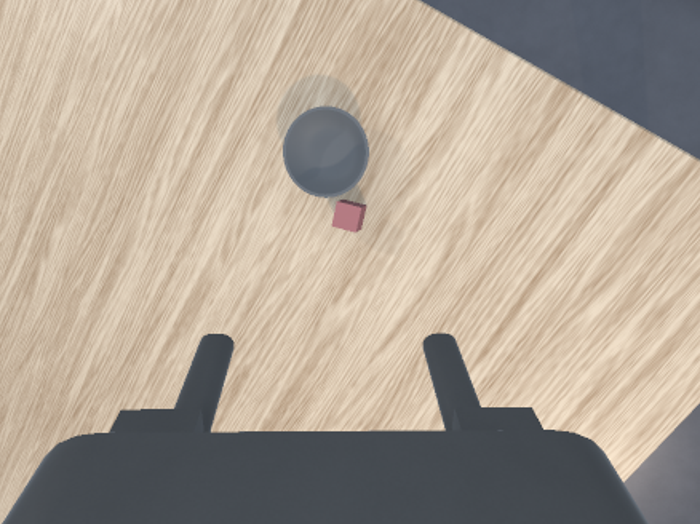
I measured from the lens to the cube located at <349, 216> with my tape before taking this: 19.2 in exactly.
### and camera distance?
19.2 in

